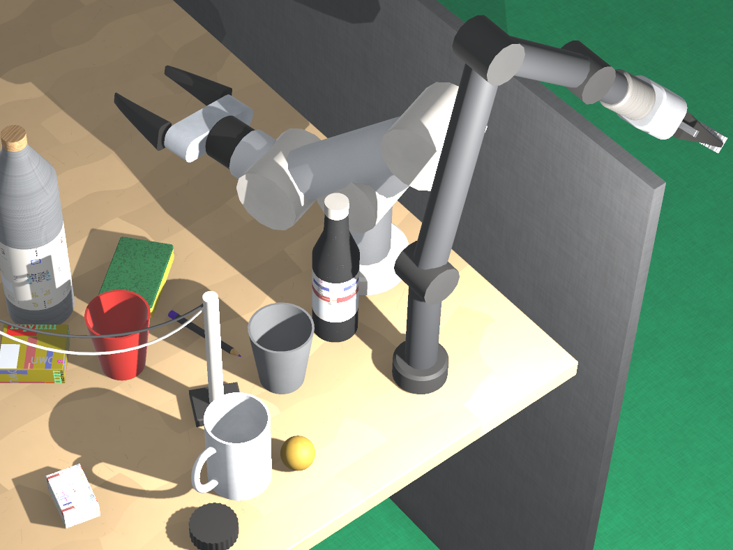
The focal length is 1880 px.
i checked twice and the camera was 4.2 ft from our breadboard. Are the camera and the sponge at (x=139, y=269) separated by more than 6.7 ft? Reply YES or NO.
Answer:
YES
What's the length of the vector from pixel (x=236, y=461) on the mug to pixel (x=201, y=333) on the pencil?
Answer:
~0.9 ft
